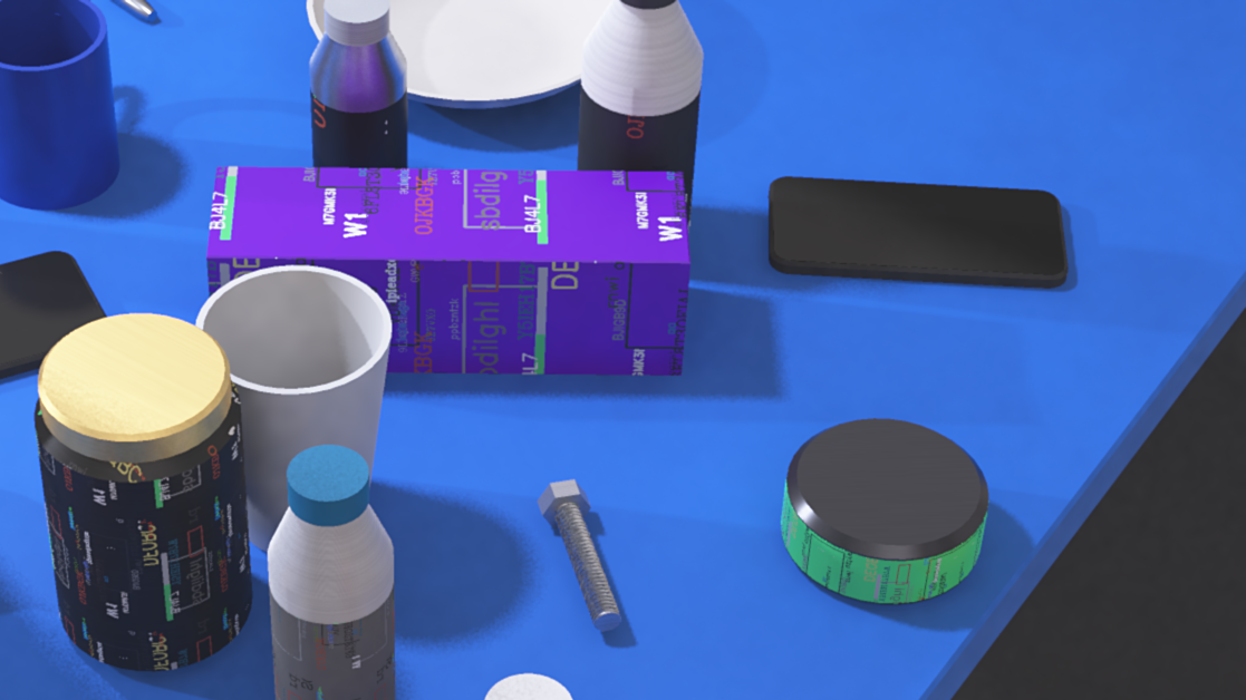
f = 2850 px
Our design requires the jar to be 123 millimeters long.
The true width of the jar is 77 millimeters.
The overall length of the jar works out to 145 millimeters.
